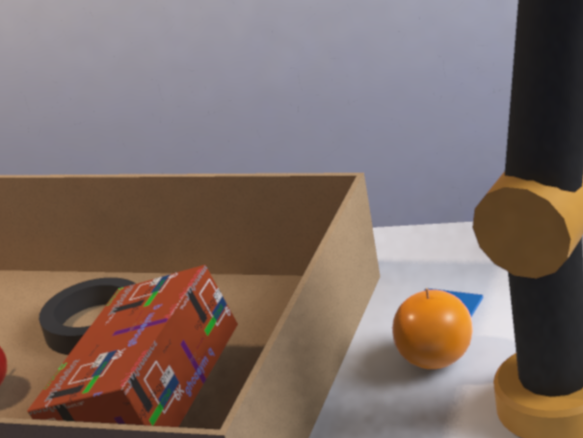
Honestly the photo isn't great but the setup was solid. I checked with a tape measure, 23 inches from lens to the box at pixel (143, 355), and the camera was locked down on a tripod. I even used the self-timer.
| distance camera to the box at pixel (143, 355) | 23 inches |
